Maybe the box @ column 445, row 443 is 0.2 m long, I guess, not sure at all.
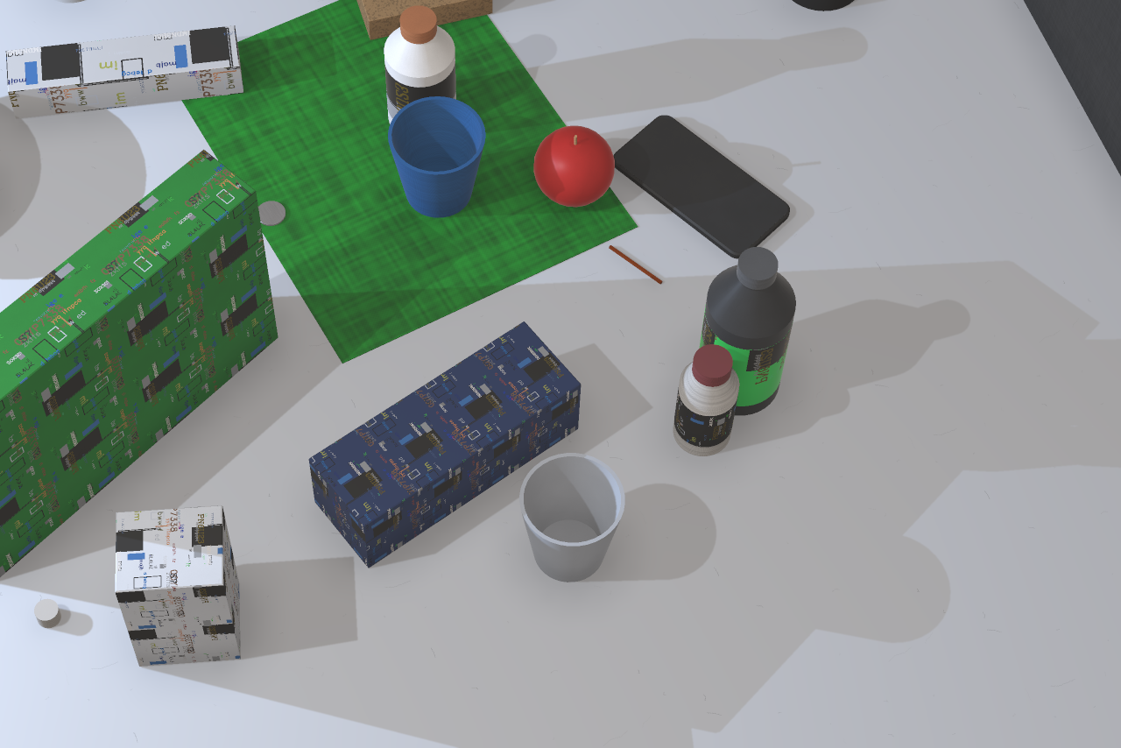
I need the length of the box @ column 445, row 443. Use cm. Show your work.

Depth ≈ 173.8 cm
Edge pixels: (329, 519), (562, 364)
Size in the image = √((562 − 329)² + (519 − 364)²) = 280 px
Focal length ≈ 2270 px
Physical size = depth × size in the image / focal length = 173.8 × 280 / 2270 = 21.4 cm
